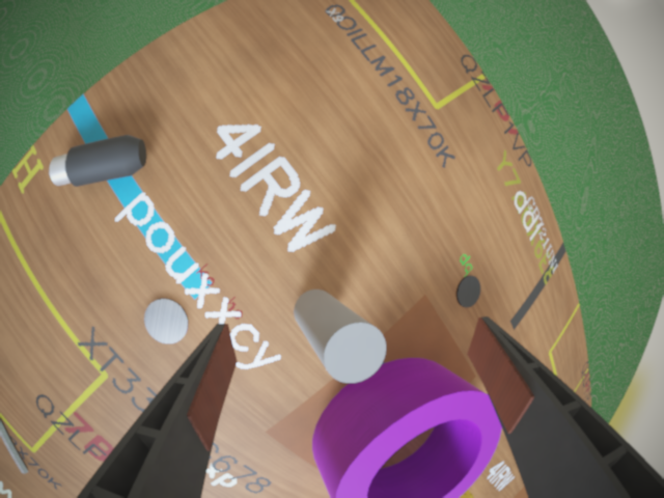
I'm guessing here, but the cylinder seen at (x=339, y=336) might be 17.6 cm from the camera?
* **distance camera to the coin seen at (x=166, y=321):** 12.7 cm
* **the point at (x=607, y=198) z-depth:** 158 cm
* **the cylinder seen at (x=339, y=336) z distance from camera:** 9.4 cm
